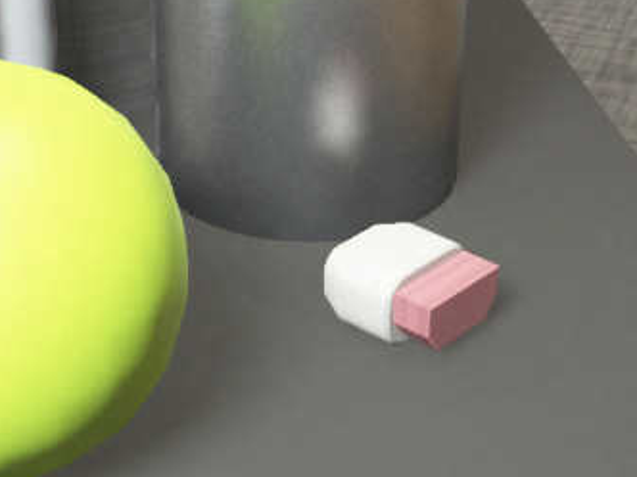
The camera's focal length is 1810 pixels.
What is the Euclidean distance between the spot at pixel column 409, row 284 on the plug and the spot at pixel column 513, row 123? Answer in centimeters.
It's about 10.6 cm.

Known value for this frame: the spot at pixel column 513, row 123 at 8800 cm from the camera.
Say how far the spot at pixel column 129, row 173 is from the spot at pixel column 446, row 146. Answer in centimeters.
It's about 12.3 cm.

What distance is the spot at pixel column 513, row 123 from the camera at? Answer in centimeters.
About 45.2 cm, going by the photo. Is 8800 cm a typo?

